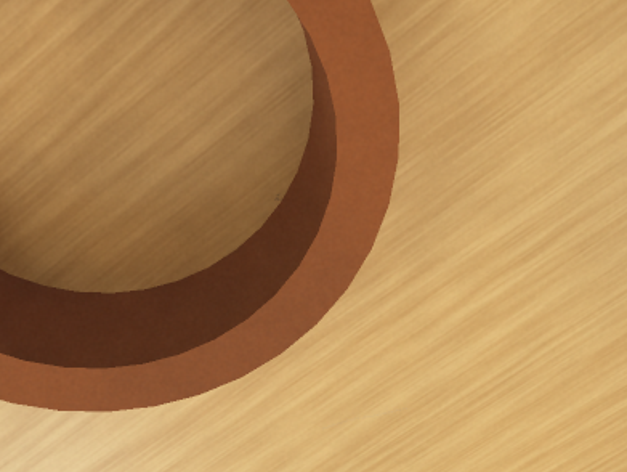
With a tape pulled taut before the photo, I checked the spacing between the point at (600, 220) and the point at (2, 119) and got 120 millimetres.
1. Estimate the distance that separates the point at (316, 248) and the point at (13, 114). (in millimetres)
60
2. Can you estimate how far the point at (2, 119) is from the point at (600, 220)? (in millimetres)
120
